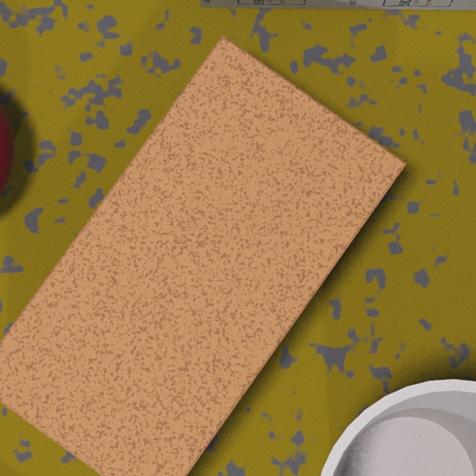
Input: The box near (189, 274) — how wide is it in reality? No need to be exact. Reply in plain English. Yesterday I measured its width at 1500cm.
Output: About 7cm, going by the photo. Is 1500cm a typo?
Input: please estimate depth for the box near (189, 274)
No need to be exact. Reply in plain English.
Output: Roughly 36cm.
